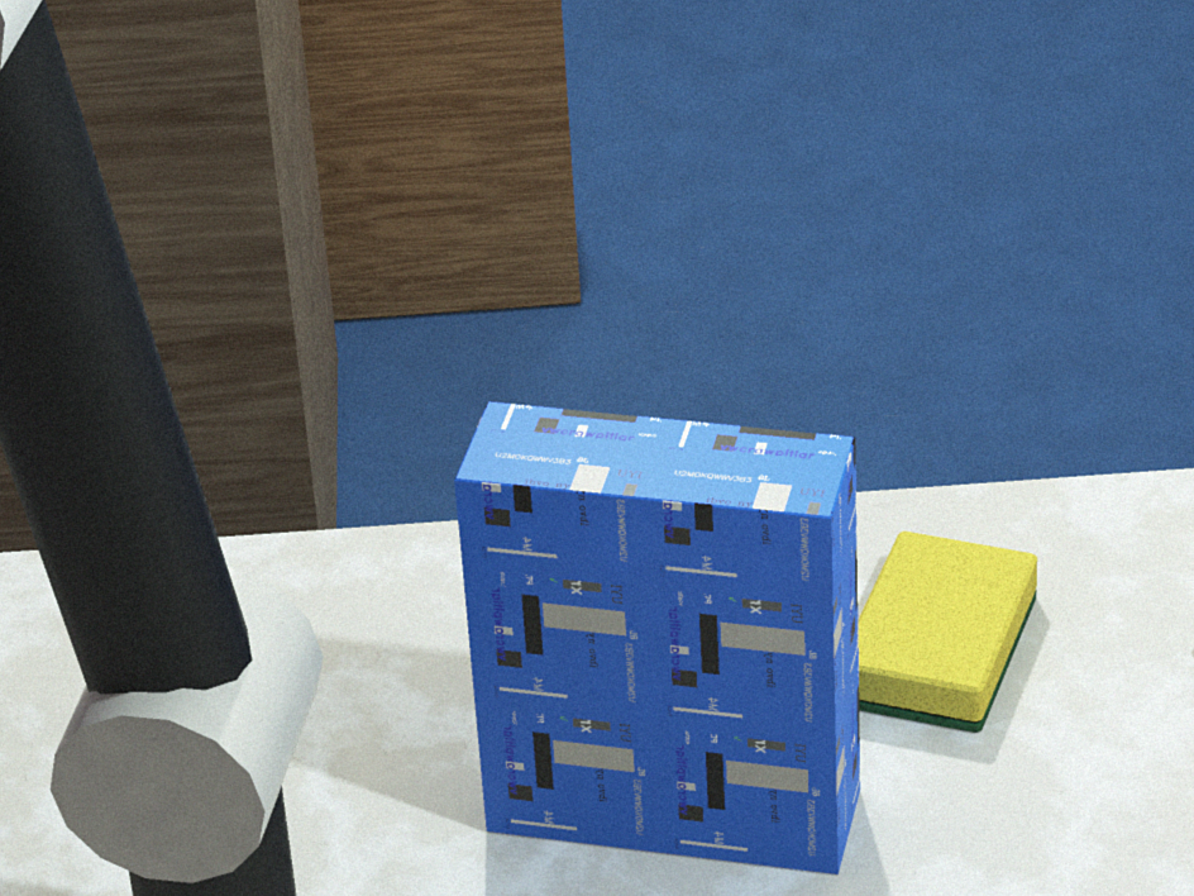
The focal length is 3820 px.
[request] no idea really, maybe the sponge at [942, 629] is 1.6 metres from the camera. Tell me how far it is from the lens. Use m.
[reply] The sponge at [942, 629] has a depth from the camera of 1.81 metres.
